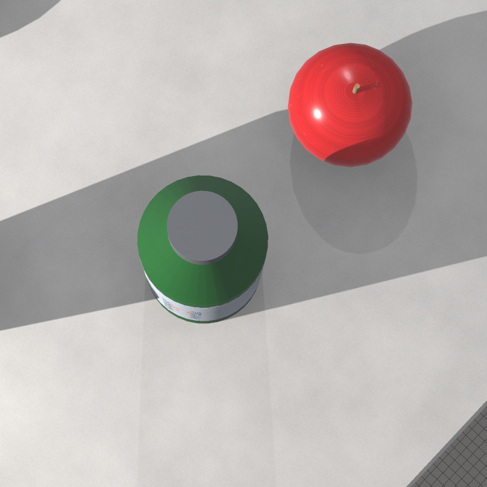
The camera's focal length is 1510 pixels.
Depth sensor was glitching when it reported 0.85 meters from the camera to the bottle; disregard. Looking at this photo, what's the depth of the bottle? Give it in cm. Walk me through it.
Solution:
Real size ~ 5.8 cm
Edges: (143, 269), (266, 228)
Apparent size = sqrt((266 - 143)**2 + (269 - 228)**2) = 130 px
Distance = focal length * real size / apparent size = 1510 * 5.8 / 130 = 67.4 cm
